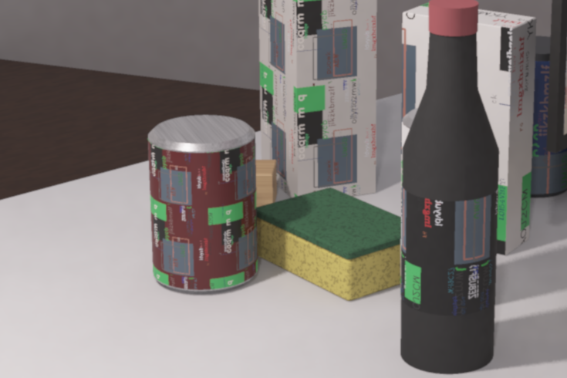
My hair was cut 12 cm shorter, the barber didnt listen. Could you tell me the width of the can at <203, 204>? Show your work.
Distance ≈ 111.2 cm
Opposite edges: (150, 205), (256, 203)
Apparent size = √((256 - 150)² + (205 - 203)²) = 106 px
Focal length ≈ 1600 px
True size = distance · apparent size / focal length = 111.2 · 106 / 1600 = 7.4 cm
